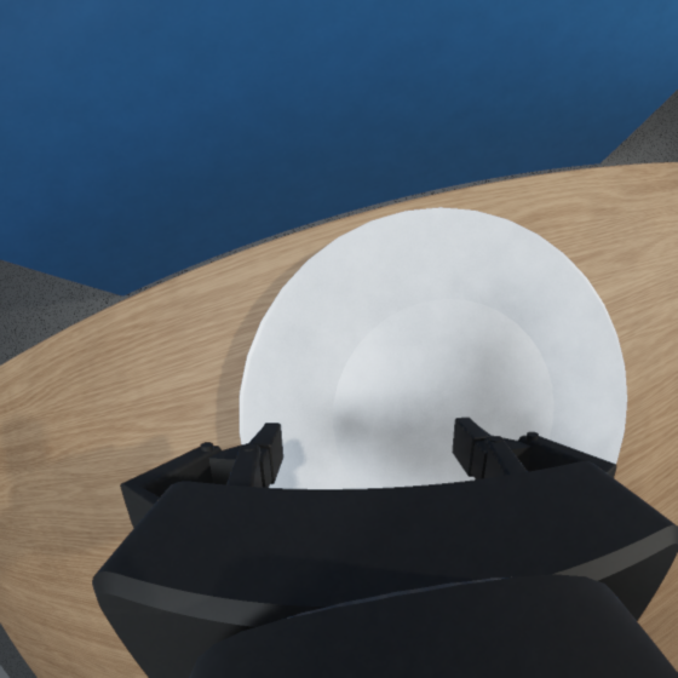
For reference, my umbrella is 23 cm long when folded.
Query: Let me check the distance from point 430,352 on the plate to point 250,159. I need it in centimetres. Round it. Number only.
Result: 61
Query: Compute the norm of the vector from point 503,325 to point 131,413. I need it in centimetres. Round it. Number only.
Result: 28
